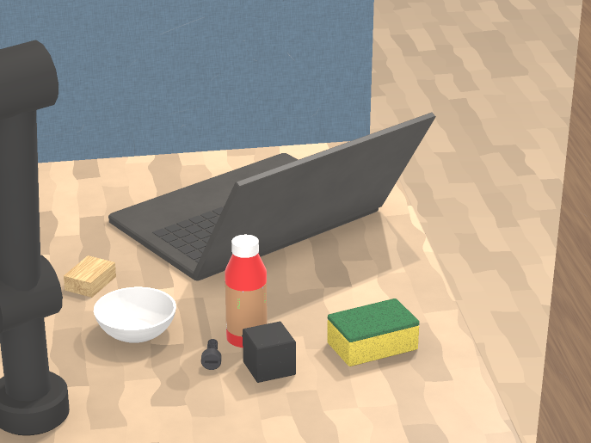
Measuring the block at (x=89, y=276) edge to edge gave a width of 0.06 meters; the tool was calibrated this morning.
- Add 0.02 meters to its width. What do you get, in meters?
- Going by the figure you gave, it's 0.08 meters.
